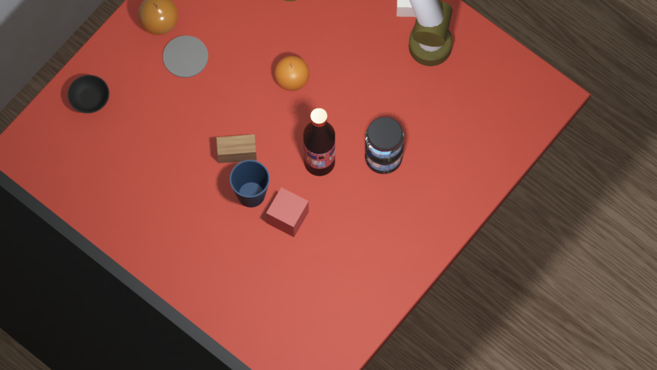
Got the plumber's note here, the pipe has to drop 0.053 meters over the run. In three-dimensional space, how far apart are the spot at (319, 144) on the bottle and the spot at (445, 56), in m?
About 0.36 m.
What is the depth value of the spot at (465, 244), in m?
About 4.41 m.
